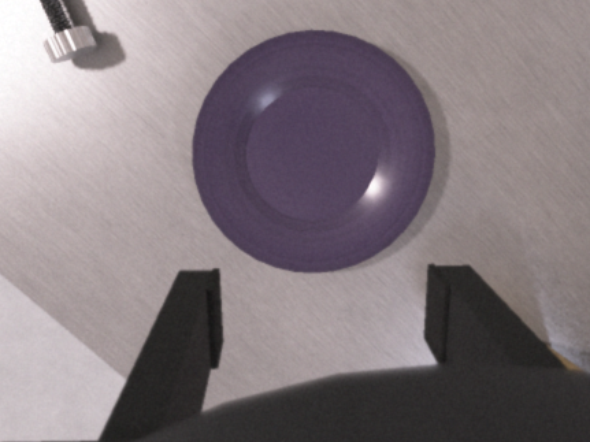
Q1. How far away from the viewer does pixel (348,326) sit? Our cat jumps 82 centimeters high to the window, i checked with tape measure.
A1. It's roughly 41.3 centimeters from the lens.

